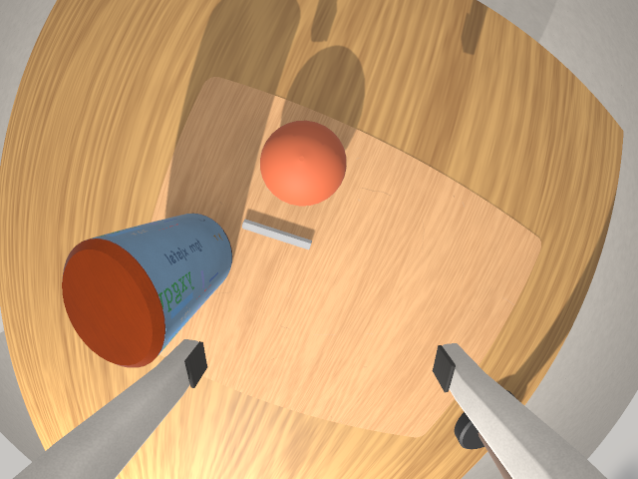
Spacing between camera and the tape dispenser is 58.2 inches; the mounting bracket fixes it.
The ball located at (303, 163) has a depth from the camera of 6 inches.
